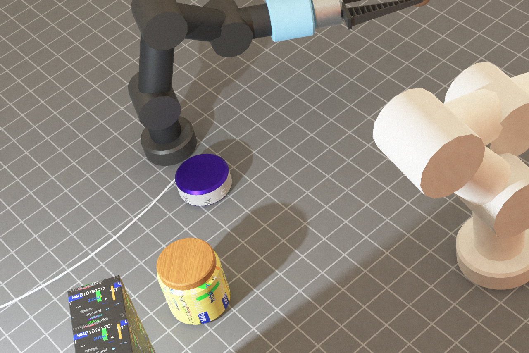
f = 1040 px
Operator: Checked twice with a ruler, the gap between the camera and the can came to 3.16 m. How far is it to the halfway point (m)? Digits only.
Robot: 1.58
